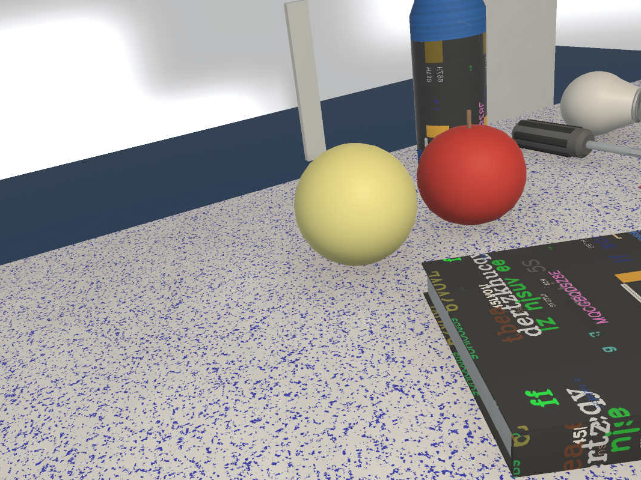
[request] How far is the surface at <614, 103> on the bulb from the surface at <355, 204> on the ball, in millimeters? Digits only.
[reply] 269
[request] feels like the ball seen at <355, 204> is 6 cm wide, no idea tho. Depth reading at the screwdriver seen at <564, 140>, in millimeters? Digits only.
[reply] 436
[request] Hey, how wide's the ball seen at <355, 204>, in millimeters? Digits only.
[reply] 64
